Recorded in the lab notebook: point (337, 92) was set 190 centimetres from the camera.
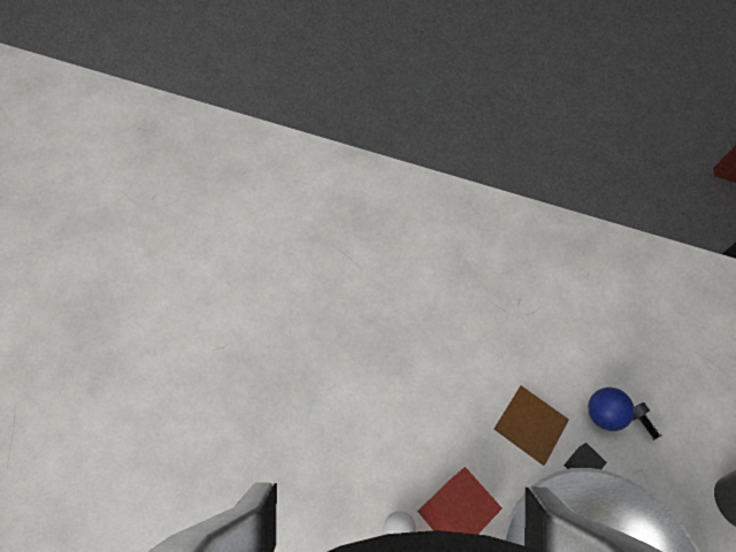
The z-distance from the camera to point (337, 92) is 190 centimetres.
